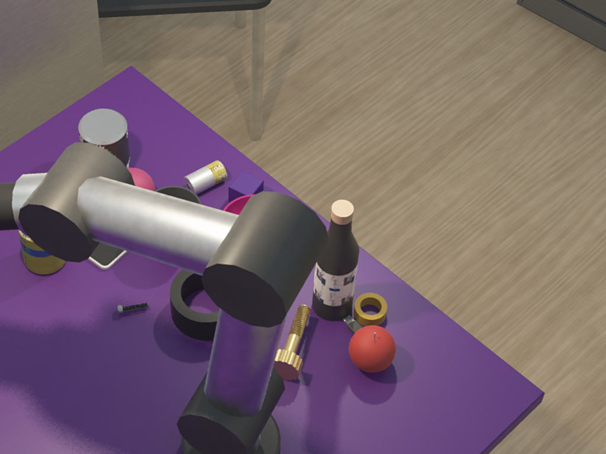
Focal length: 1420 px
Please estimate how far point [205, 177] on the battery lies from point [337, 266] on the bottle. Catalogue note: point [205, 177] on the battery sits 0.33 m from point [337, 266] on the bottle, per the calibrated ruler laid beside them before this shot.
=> 0.33 m
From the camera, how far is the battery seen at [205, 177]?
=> 2.22 m
